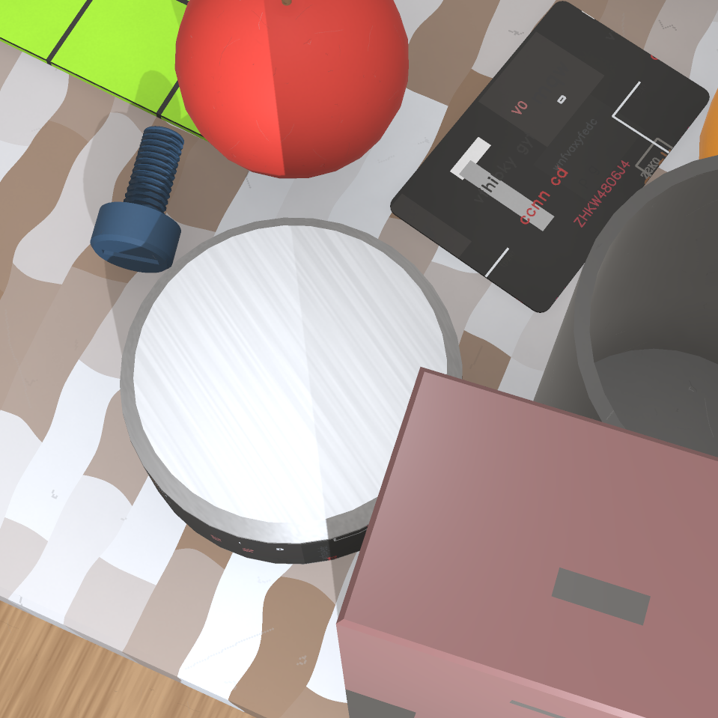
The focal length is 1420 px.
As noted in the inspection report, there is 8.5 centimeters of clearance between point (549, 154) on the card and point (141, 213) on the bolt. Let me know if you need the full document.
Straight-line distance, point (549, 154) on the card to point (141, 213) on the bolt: 8.5 centimeters.
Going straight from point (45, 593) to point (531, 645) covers 15.4 centimeters.
